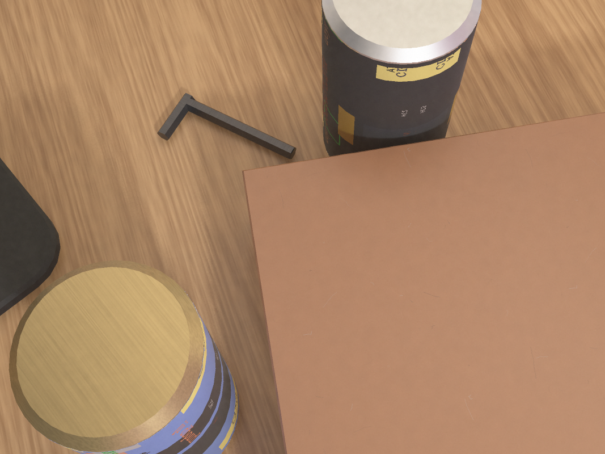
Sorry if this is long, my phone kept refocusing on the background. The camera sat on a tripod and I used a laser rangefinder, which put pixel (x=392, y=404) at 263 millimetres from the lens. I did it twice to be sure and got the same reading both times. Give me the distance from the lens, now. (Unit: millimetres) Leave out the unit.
263
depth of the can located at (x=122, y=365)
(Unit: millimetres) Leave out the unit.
220
